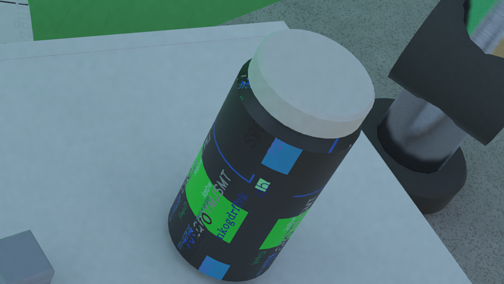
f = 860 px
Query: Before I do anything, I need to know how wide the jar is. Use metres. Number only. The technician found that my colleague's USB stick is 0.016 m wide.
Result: 0.061
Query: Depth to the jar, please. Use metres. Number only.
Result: 0.383
